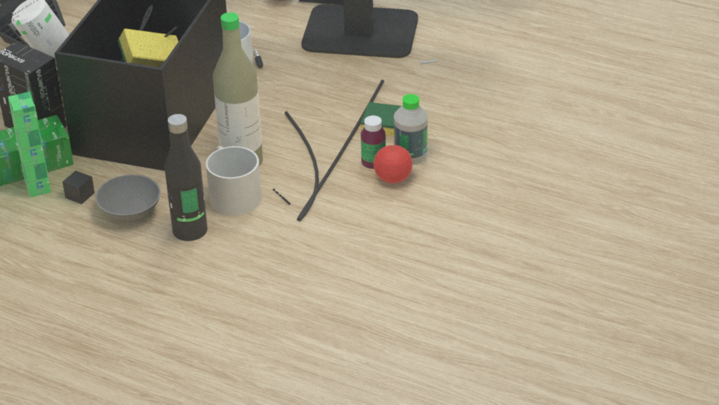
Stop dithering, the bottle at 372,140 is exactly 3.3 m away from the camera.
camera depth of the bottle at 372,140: 3.3 m
